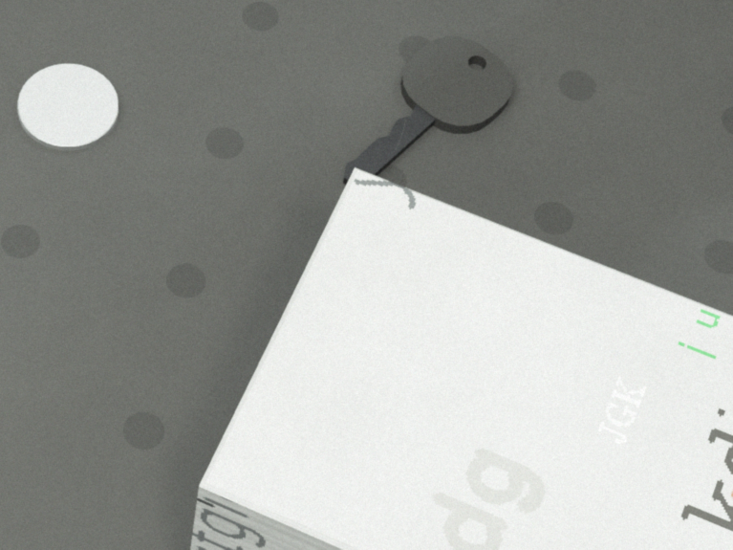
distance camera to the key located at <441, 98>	46.2 centimeters
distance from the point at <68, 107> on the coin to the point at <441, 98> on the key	8 centimeters
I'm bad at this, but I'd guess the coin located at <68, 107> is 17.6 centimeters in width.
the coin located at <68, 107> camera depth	46.2 centimeters
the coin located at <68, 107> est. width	2.2 centimeters
